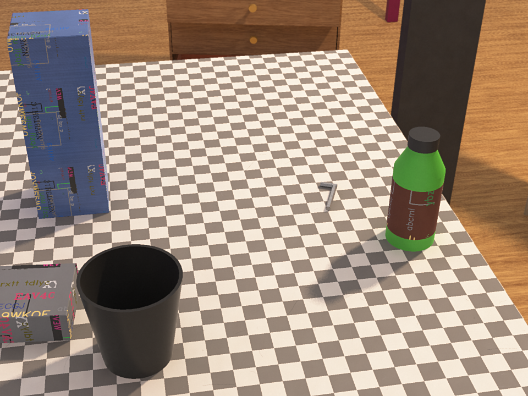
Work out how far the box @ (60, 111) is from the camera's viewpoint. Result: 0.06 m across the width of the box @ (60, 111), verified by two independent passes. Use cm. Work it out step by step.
Physical size = 6.0 cm (as stated)
Endpoints: (20, 117), (99, 108)
Size in pixels = √((99 − 20)² + (117 − 108)²) = 80 px
Focal length ≈ 790 px
Distance from the camera = focal length × physical size ÷ size in pixels = 790 × 6.0 ÷ 80 = 59.2 cm
